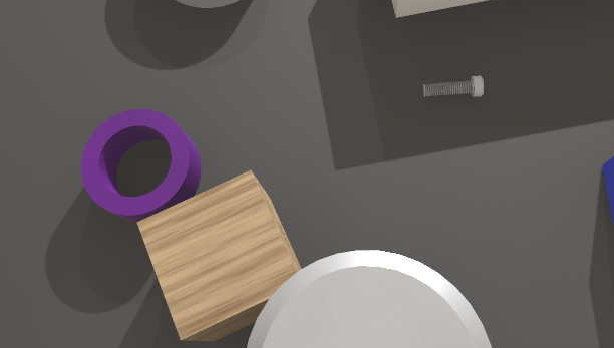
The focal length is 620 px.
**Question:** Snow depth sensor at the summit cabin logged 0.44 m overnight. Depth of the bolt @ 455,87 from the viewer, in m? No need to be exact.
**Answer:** about 0.27 m

